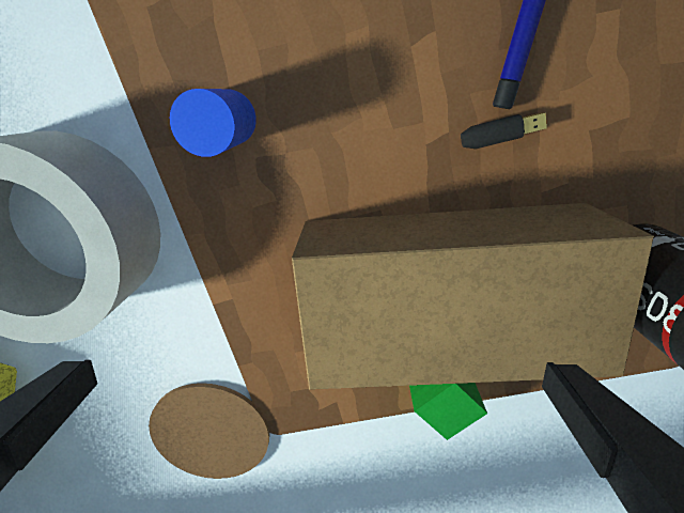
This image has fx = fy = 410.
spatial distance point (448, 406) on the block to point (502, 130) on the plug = 16.6 centimetres
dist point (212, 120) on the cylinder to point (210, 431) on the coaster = 23.2 centimetres
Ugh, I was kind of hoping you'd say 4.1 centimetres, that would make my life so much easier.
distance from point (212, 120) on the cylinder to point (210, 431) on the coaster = 23.2 centimetres
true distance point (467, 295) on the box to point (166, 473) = 29.2 centimetres
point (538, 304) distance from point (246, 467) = 25.3 centimetres
